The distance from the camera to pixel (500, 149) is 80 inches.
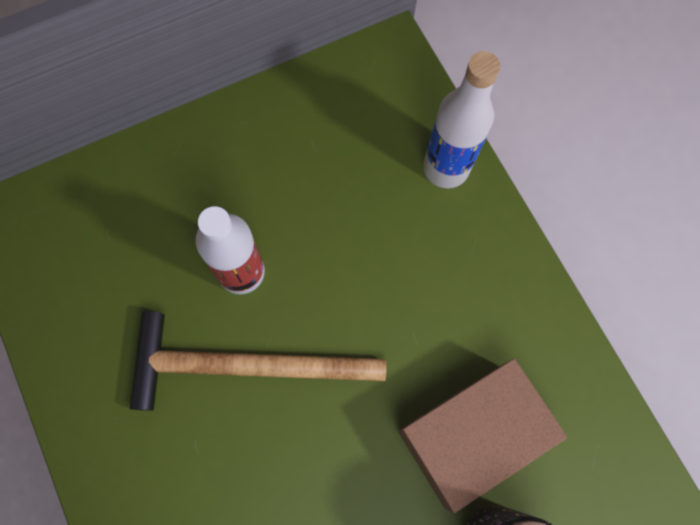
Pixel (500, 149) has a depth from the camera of 80 inches.
